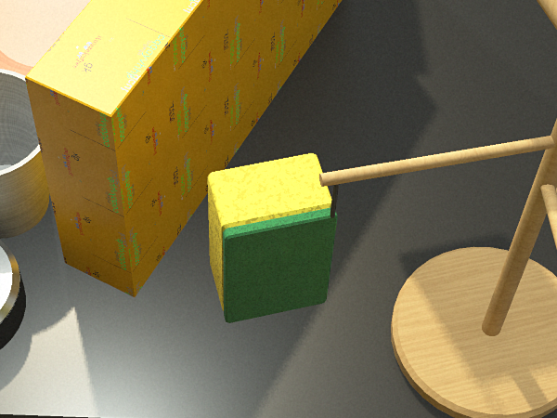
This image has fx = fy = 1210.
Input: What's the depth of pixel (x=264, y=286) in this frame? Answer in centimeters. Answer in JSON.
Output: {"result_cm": 63.3}
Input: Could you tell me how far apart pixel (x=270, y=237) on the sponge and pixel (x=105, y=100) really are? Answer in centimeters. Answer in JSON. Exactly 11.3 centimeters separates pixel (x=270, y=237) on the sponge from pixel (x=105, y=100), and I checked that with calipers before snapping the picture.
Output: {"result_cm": 11.3}
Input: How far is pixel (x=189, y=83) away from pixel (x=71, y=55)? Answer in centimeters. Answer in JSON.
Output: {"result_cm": 8.5}
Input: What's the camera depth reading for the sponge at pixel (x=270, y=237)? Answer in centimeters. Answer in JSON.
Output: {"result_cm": 59.7}
